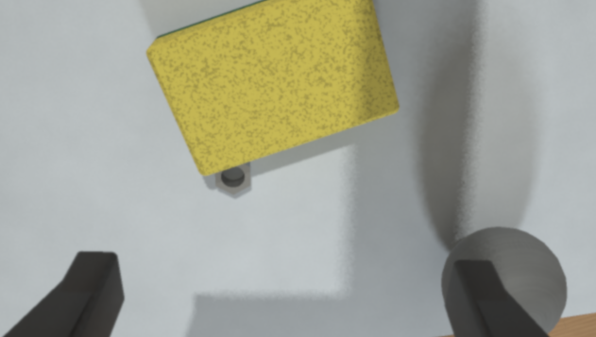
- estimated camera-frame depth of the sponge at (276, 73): 21.7 cm
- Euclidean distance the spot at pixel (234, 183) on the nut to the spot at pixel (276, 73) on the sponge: 6.4 cm
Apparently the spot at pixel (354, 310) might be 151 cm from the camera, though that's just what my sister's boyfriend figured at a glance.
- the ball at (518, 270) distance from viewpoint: 23.9 cm
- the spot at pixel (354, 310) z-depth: 29.9 cm
